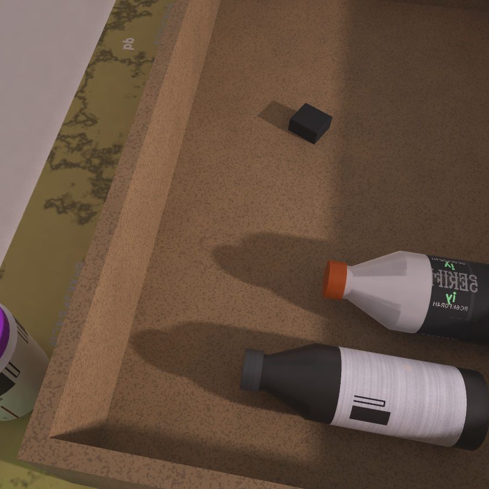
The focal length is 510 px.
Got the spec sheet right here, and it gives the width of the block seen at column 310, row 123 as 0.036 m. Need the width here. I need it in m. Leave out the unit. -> 0.036
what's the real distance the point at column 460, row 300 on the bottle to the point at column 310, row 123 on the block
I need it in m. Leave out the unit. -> 0.231
